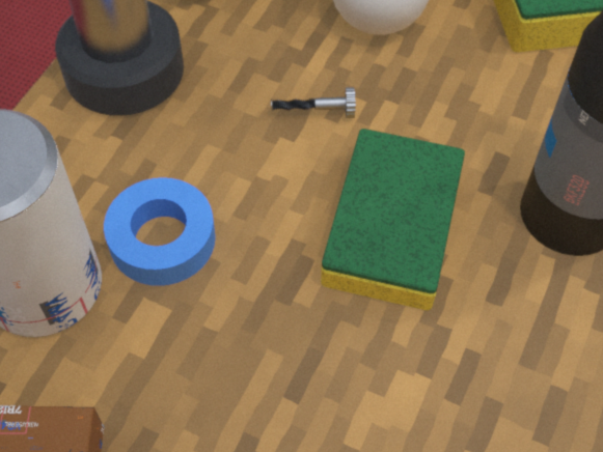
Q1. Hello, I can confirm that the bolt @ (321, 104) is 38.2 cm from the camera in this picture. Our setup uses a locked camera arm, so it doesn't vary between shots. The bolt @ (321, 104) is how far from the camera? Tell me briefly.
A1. The bolt @ (321, 104) sits 38.2 cm from the camera.

